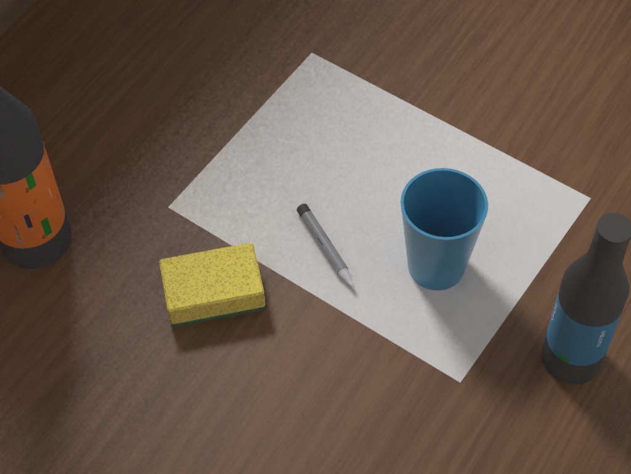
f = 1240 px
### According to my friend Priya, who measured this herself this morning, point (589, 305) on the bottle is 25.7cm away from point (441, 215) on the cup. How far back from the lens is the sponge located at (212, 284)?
143.5cm from the camera.

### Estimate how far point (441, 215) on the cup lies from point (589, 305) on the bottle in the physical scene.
I get 25.7cm.

